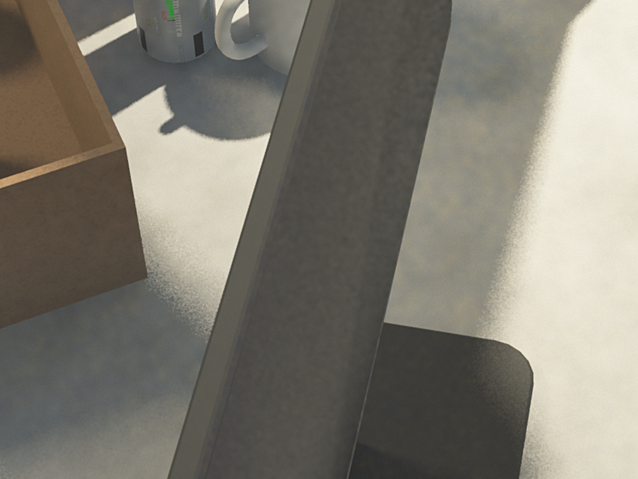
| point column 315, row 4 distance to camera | 22 in |
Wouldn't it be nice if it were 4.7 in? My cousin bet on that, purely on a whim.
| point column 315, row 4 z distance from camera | 22 in |
